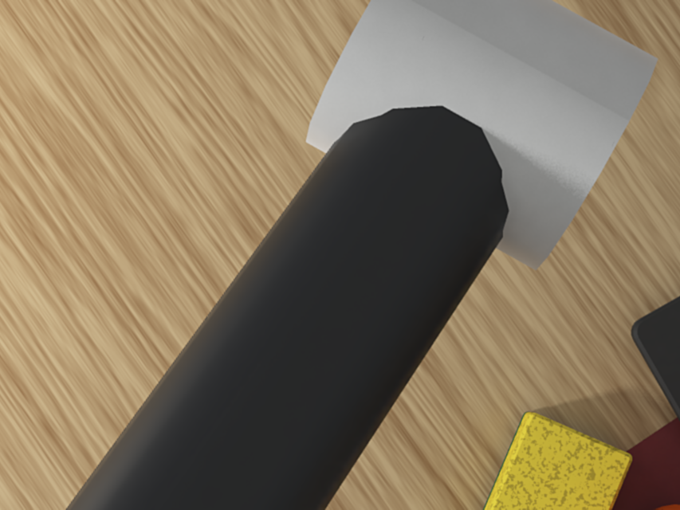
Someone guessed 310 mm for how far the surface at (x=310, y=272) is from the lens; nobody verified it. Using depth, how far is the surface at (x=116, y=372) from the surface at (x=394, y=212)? Straight line: 502 mm.
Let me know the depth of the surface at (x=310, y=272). That's 448 mm.
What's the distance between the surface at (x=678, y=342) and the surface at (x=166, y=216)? Close to 325 mm.
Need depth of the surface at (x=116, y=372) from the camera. Estimated at 927 mm.
